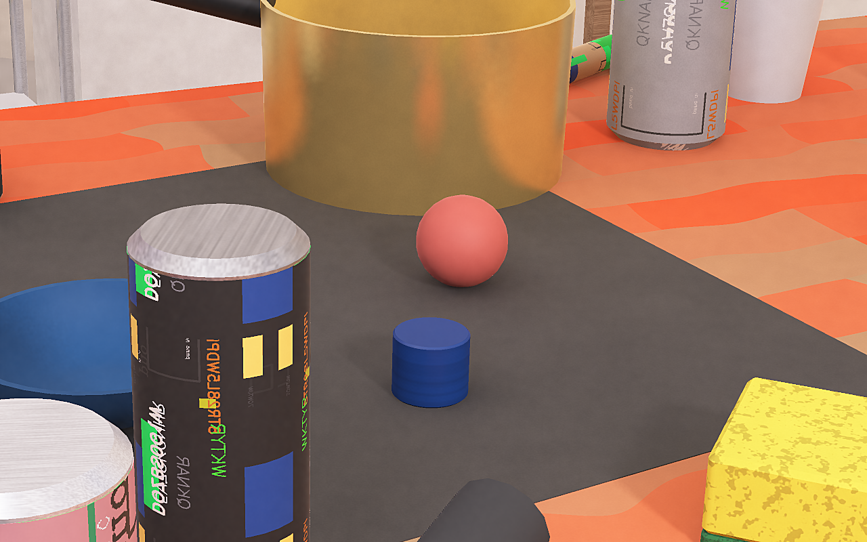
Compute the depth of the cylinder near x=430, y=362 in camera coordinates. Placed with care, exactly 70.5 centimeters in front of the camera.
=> 70.5 centimeters
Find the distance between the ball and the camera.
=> ~80.6 centimeters
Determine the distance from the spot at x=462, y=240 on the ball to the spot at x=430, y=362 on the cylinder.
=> ~11.3 centimeters
